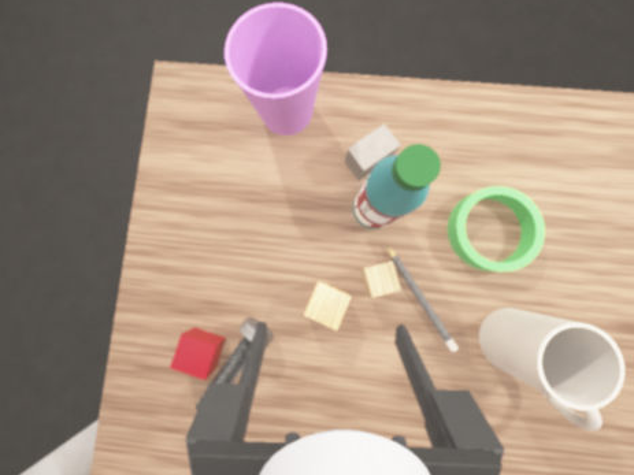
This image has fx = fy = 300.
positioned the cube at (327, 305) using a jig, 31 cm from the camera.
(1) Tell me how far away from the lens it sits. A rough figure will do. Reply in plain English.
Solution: Using the given value, 31 cm.
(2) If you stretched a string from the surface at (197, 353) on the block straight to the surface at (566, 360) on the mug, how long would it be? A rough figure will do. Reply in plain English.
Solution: It comes to 37 cm.
